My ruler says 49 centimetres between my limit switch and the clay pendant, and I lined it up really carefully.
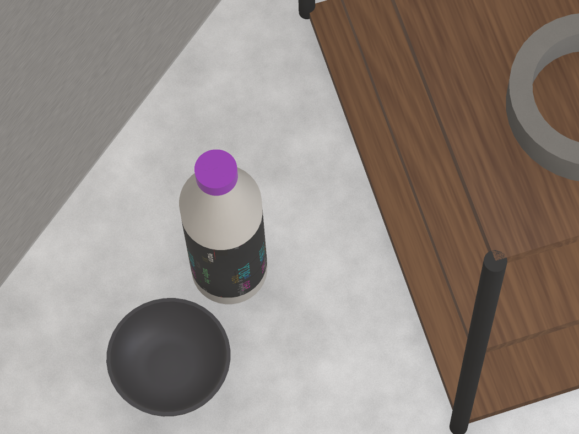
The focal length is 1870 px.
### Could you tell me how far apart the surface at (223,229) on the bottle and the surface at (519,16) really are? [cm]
~29 centimetres

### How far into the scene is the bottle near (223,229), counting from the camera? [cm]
~134.5 centimetres

